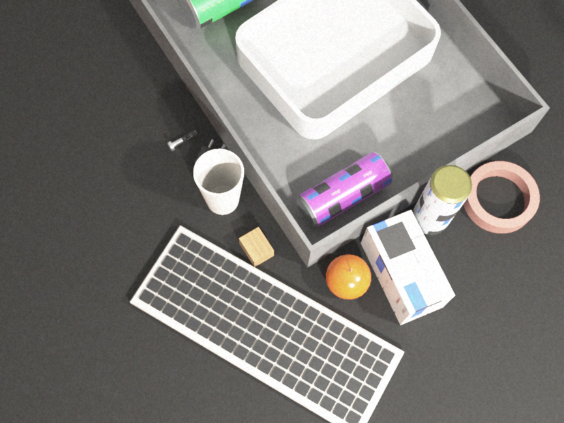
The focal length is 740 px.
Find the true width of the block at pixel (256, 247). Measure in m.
0.036
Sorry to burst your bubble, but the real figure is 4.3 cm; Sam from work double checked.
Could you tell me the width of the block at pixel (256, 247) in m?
0.043
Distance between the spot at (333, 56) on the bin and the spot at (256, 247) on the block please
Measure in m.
0.409
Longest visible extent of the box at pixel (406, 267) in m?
0.163
